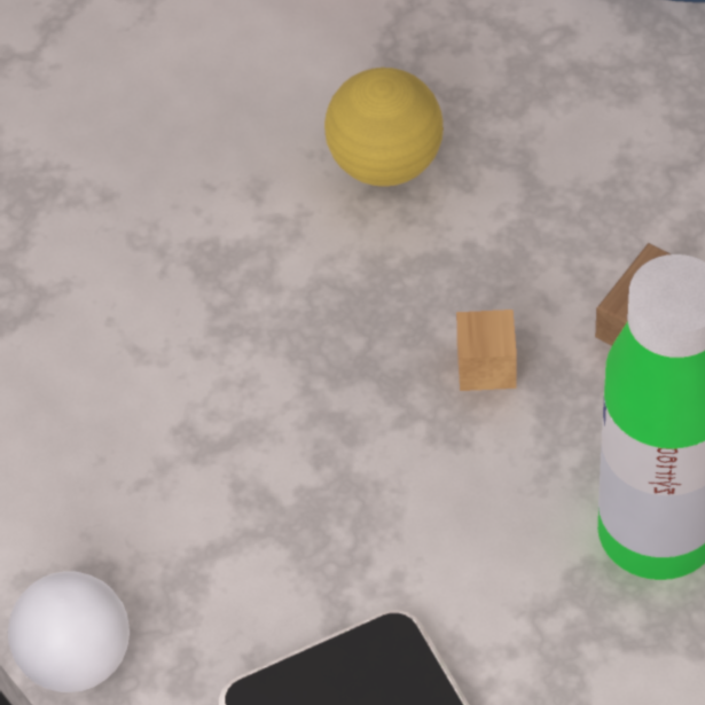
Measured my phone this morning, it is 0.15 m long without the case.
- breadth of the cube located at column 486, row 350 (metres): 0.02
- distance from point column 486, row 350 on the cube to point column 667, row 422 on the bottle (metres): 0.125
